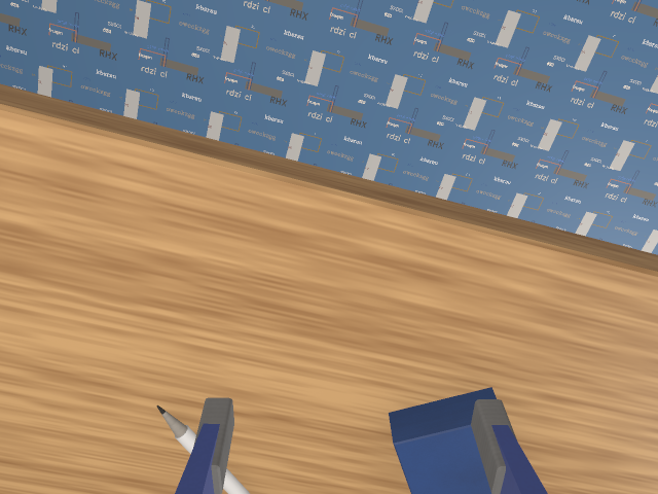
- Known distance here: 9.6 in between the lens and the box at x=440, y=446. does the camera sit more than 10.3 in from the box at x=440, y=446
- No.
